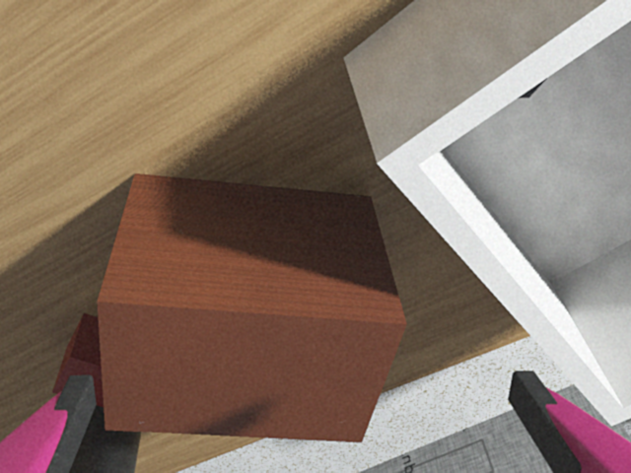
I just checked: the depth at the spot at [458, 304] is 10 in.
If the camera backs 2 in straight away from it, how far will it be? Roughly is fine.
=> 12 in
